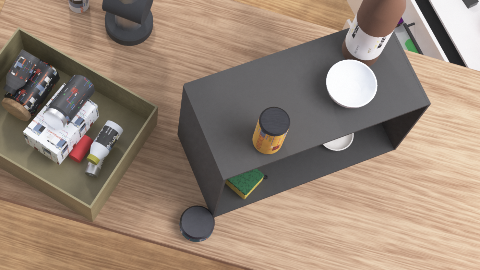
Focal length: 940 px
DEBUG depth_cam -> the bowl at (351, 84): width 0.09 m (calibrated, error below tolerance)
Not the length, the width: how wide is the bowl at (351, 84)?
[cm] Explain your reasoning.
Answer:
Actual span = 9.0 cm (as stated)
There's nothing to calculate: the width is 9.0 cm.
